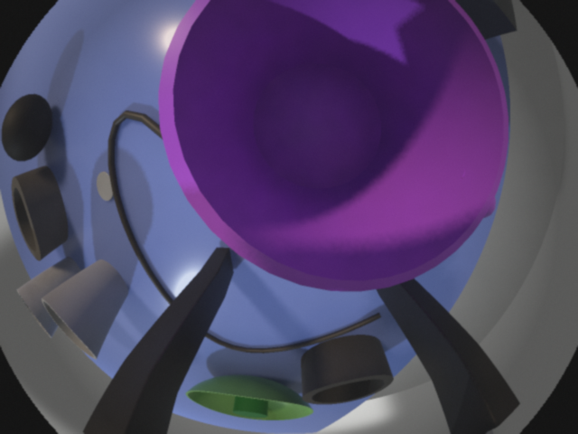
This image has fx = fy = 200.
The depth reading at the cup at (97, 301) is 0.097 m.
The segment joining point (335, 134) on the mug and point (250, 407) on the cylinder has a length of 0.313 m.
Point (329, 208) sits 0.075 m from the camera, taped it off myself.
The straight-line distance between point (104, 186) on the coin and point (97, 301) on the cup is 0.097 m.
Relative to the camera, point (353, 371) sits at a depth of 0.125 m.
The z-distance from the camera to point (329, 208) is 0.075 m.
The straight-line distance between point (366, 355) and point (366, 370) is 0.016 m.
